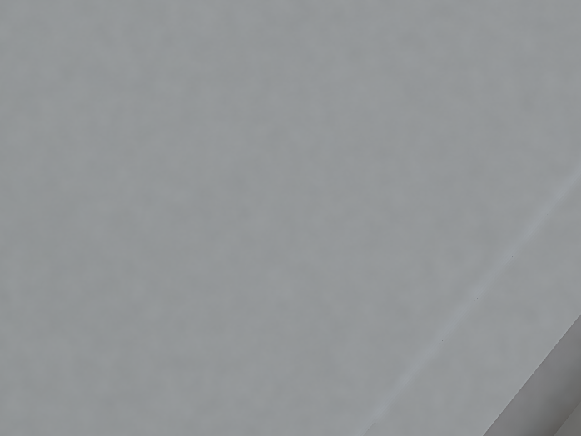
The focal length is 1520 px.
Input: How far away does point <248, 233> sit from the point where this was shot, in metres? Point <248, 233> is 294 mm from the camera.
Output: 0.294 metres
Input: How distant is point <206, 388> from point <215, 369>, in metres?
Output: 0.004 metres
